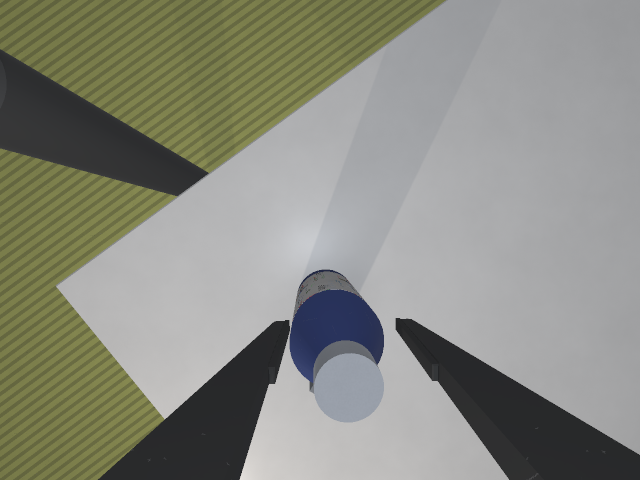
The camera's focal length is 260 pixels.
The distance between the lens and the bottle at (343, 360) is 0.11 m.
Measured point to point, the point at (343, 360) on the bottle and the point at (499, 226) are 0.24 m apart.
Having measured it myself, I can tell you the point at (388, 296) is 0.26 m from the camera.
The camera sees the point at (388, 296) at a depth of 0.26 m.
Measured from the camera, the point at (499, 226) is 0.26 m away.
